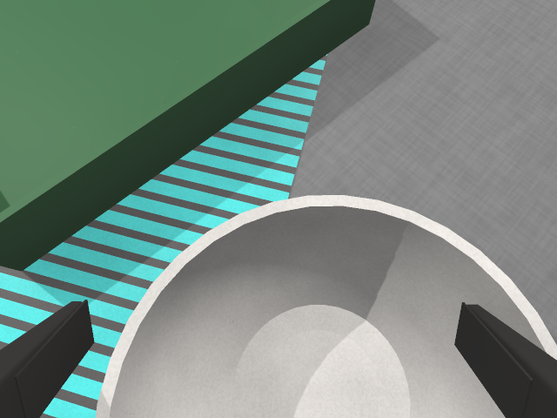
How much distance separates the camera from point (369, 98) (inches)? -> about 6 in
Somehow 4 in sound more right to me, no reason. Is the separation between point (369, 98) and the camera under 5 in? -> no
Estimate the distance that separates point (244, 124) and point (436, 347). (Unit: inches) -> about 4 in
